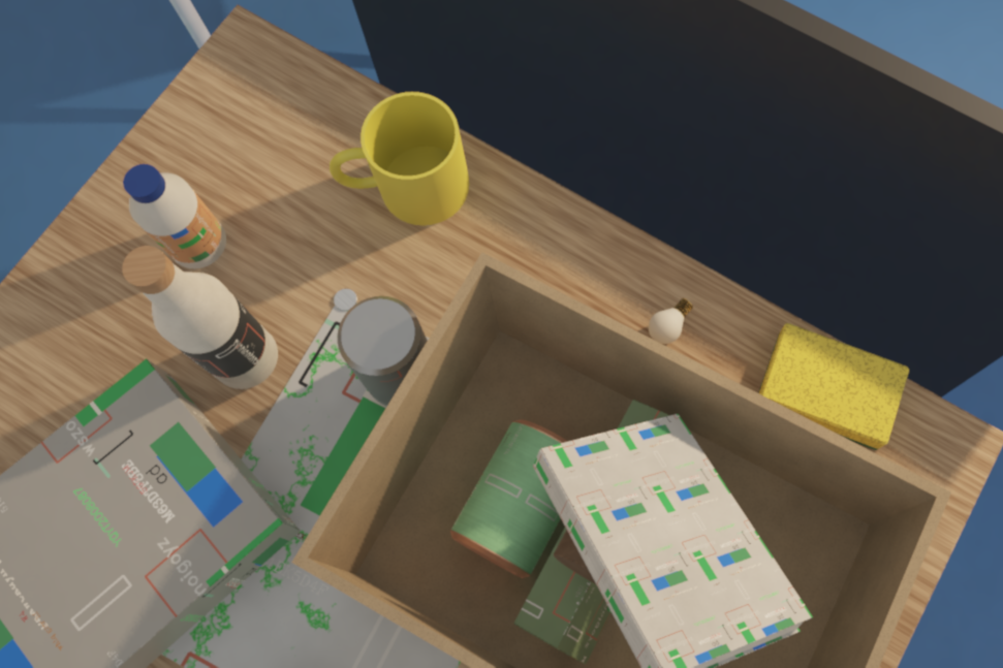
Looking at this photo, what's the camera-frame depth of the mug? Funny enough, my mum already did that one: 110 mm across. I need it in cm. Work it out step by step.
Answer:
Physical span = 11.0 cm (as stated)
Edge pixels: (362, 125), (468, 188)
Apparent span = sqrt((468 - 362)^2 + (188 - 125)^2) = 123 px
Focal length ≈ 1010 px
Depth = focal length * physical span / apparent span = 1010 * 11.0 / 123 = 90.3 cm
